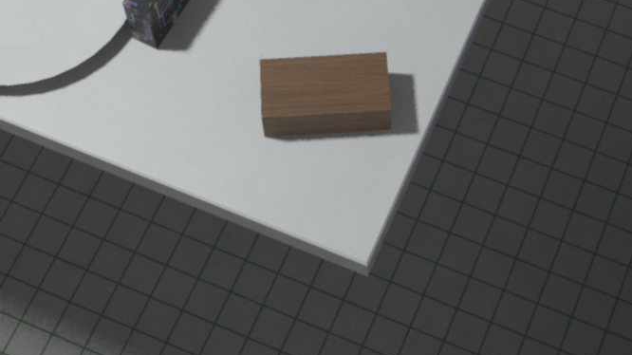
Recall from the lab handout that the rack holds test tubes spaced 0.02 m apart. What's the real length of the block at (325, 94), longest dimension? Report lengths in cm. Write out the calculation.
Distance from the camera ≈ 138.8 cm
Opposite edges: (261, 98), (389, 90)
Span in the image = sqrt((389 - 261)^2 + (98 - 90)^2) = 128 px
Focal length ≈ 1530 px
Actual span = distance from the camera * span in the image / focal length = 138.8 * 128 / 1530 = 11.6 cm
